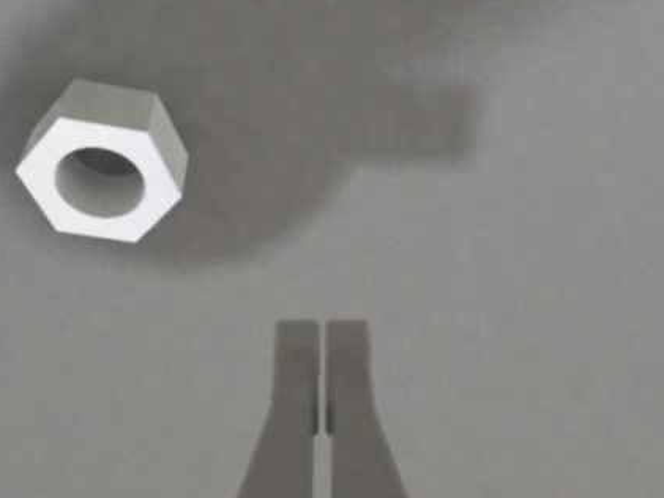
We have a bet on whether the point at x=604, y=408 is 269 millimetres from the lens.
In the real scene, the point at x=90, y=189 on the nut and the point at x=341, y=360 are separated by 111 millimetres, point to point.
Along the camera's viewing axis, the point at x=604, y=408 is 278 millimetres out.
